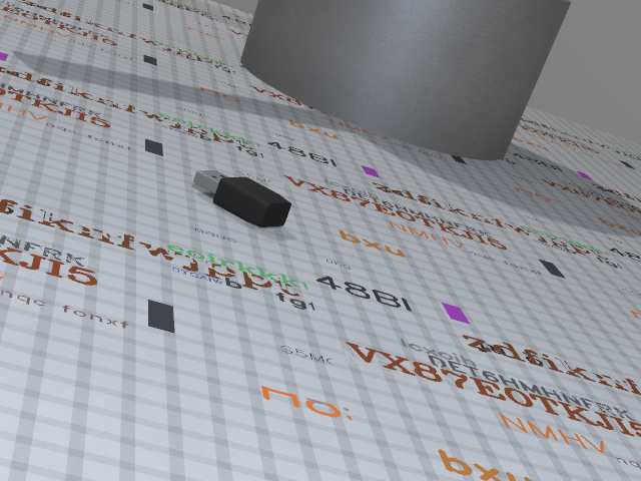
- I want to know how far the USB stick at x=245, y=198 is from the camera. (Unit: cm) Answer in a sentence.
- It's 45.2cm away.
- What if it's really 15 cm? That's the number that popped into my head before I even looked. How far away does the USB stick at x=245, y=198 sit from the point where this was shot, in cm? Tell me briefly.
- Around 45.2cm.
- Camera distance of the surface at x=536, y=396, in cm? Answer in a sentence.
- I'd say 38.7cm.
